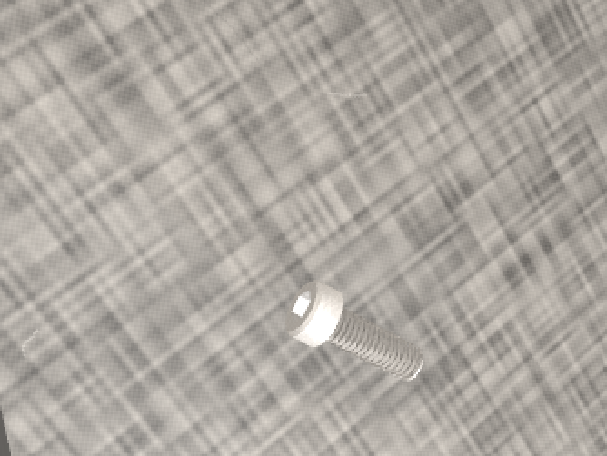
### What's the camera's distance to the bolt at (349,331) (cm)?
approximately 14.4cm

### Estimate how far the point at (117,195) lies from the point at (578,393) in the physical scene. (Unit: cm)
approximately 12cm

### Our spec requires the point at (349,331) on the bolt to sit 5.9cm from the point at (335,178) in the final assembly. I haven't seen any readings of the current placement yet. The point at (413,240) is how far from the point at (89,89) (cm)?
approximately 7.4cm

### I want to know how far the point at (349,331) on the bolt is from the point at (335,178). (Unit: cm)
approximately 3.2cm

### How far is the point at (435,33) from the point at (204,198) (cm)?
approximately 6.1cm

